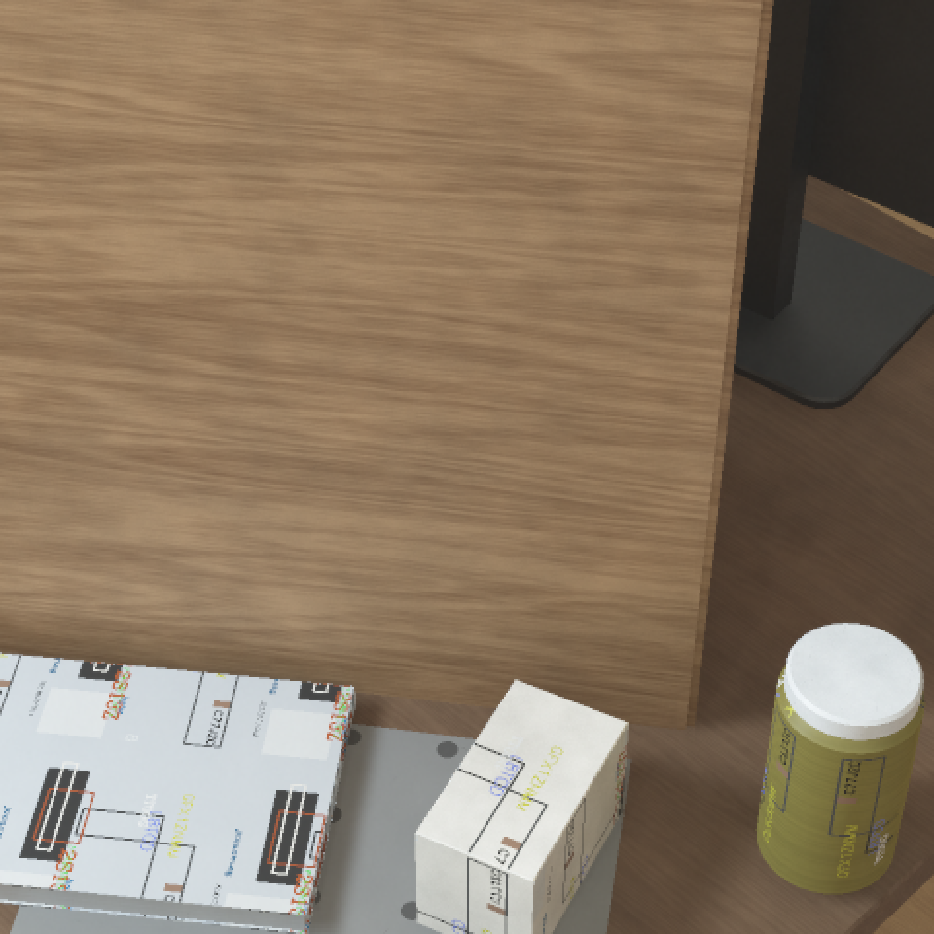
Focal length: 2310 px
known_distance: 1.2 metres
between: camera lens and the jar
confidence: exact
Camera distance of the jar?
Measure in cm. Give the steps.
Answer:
Depth ≈ 120.0 cm (as stated)
So the depth is 120.0 cm.
